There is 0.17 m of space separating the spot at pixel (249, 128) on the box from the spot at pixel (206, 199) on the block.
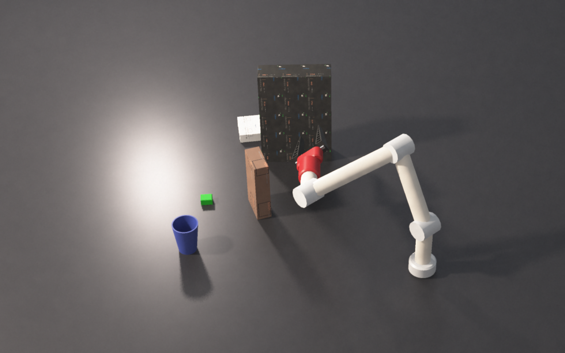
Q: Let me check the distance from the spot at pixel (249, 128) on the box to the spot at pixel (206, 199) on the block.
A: 0.17 m
